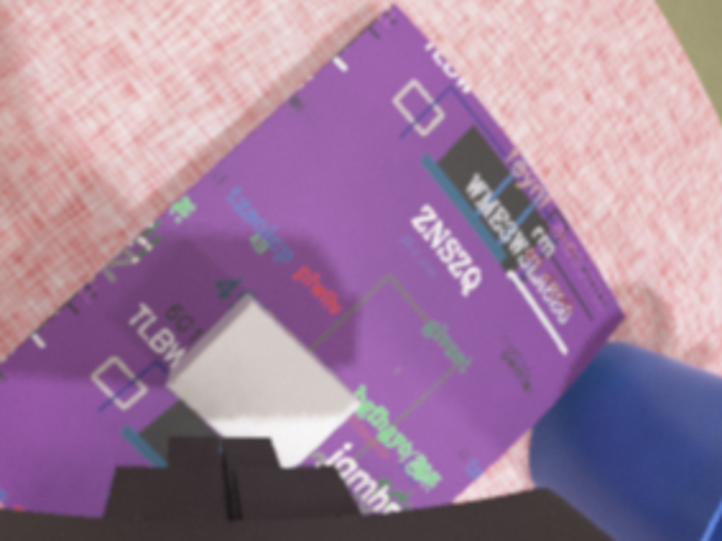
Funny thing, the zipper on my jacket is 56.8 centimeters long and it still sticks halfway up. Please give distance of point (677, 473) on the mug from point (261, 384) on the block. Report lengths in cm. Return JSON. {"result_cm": 14.8}
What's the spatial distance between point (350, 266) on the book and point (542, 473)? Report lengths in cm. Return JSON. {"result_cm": 13.9}
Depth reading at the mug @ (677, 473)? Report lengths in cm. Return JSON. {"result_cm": 16.8}
